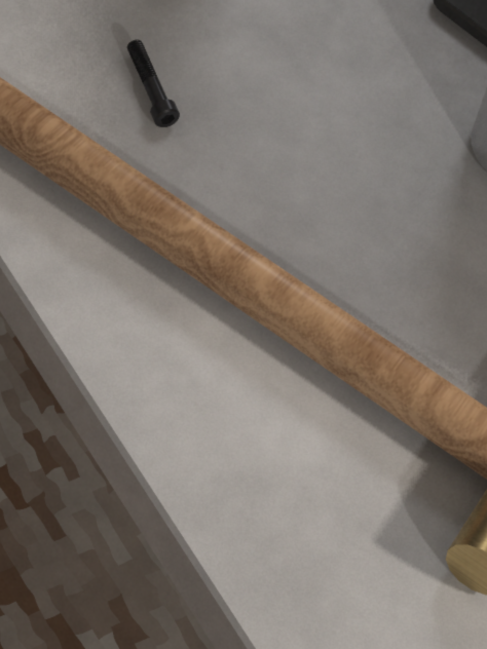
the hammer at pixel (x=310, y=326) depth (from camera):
62.6 cm
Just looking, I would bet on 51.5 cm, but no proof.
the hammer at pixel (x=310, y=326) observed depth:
62.6 cm
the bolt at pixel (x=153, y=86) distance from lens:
70.1 cm
